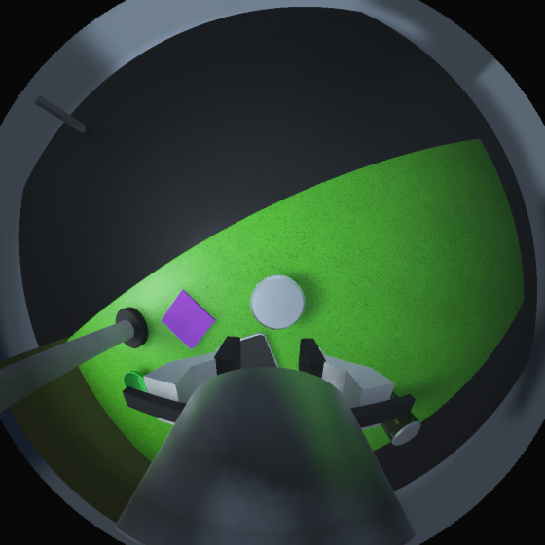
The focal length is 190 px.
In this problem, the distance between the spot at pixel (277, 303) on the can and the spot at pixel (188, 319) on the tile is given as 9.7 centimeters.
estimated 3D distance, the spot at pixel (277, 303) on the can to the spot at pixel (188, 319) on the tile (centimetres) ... 9.7
